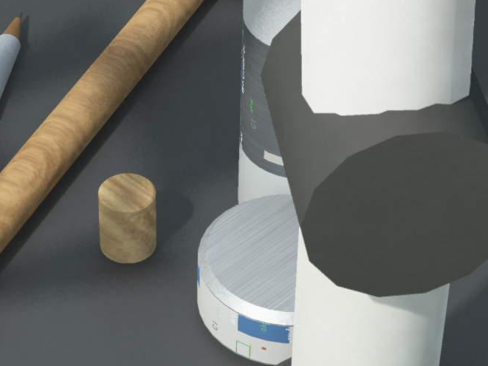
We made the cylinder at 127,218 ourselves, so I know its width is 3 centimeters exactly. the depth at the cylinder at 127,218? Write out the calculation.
Real span = 3.0 cm (your figure)
Opposite edges: (99, 218), (155, 217)
Apparent span = sqrt((155 - 99)^2 + (218 - 217)^2) = 56 px
Focal length: about 1790 px
Distance = focal length * real span / apparent span = 1790 * 3.0 / 56 = 95.9 cm
